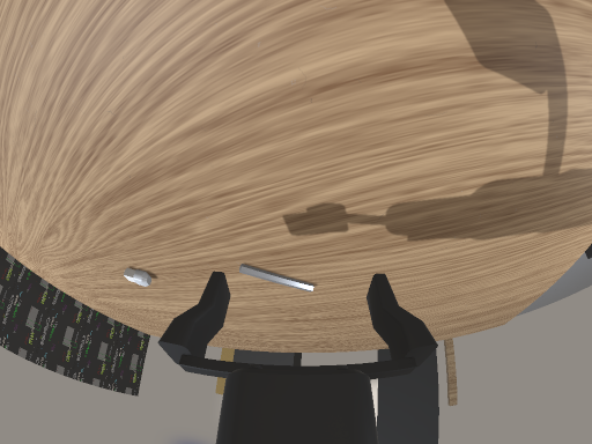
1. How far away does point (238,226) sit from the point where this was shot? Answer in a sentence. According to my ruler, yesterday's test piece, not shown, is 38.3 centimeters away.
Along the camera's viewing axis, point (238,226) is 17.4 centimeters out.
